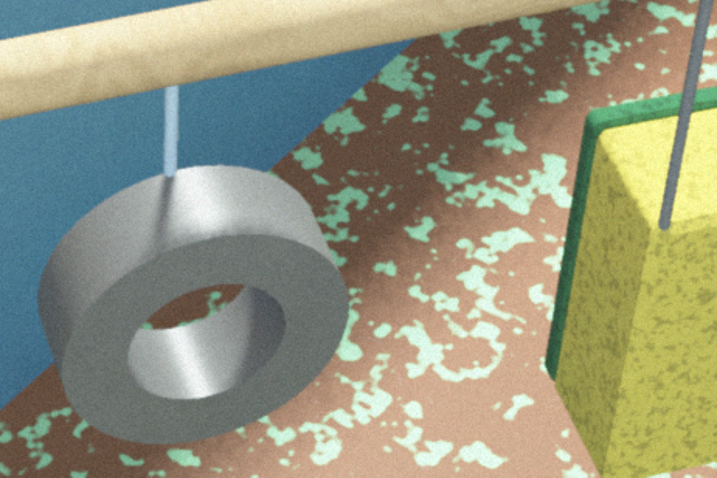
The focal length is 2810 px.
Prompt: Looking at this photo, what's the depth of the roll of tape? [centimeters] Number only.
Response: 52.5

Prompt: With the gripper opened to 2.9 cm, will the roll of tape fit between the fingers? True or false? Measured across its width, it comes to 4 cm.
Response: False.

